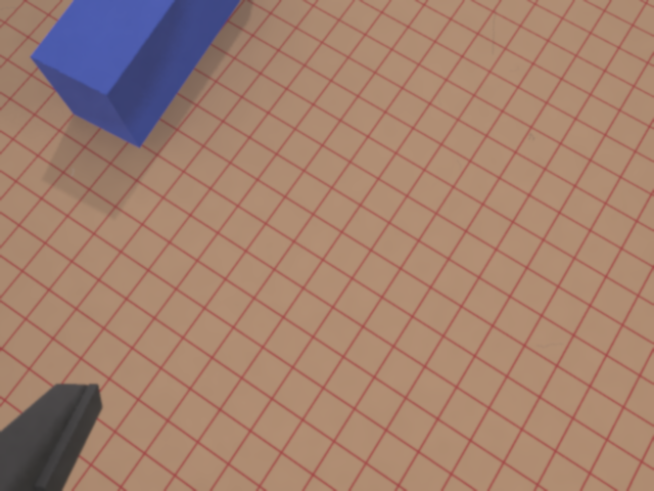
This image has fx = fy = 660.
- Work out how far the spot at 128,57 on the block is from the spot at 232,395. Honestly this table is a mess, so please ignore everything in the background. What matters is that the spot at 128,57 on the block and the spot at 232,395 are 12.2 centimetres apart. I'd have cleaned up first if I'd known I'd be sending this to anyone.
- 12.2 centimetres
